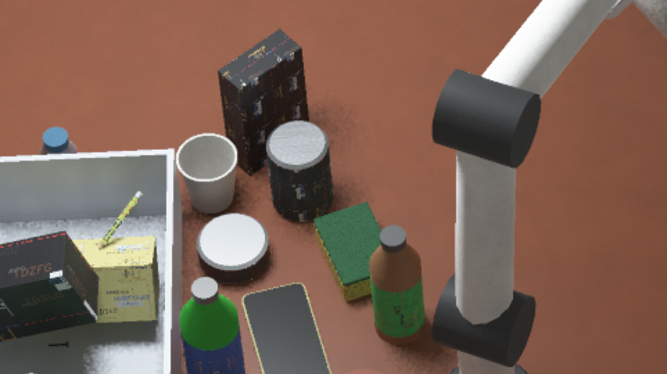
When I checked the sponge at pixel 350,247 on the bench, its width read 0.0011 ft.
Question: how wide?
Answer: I think there's been a mix-up: it looks like 0.2 ft, not 0.0011 ft.

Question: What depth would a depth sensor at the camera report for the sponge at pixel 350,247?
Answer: 16.3 ft

